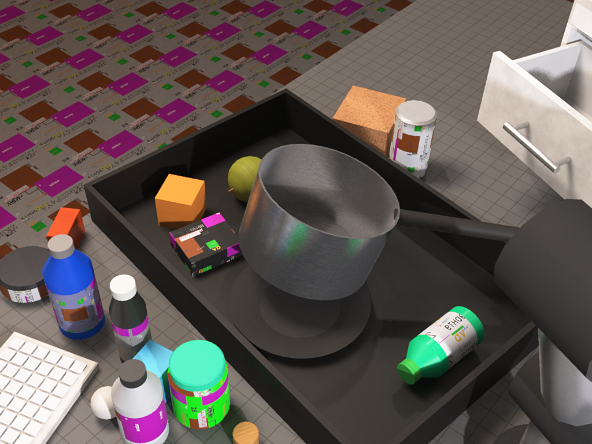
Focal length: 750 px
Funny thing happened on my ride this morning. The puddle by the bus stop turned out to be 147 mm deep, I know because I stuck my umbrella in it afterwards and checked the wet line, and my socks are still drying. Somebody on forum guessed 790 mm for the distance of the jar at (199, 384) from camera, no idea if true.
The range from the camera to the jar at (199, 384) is 855 mm.
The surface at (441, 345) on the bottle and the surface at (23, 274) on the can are 577 mm apart.
